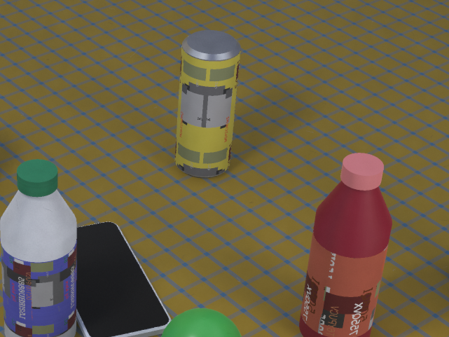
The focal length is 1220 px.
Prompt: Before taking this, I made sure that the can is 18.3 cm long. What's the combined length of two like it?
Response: 36.6 cm

